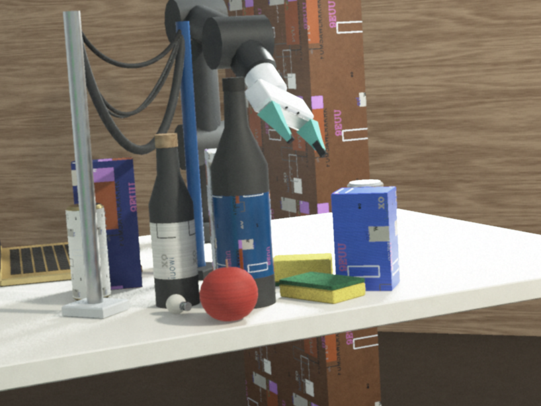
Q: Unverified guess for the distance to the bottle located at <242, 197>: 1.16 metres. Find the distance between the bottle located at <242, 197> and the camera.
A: 1.57 metres
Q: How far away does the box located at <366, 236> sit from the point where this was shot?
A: 1.65 metres
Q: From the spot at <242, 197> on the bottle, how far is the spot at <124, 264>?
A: 0.29 metres
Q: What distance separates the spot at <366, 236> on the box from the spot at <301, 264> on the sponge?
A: 0.12 metres
